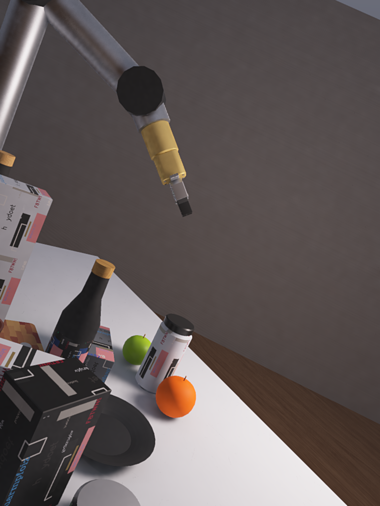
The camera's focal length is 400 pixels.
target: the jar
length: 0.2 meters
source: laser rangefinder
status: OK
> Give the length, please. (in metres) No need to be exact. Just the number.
0.2
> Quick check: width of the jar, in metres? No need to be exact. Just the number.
0.08
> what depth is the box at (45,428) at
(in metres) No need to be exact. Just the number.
0.47
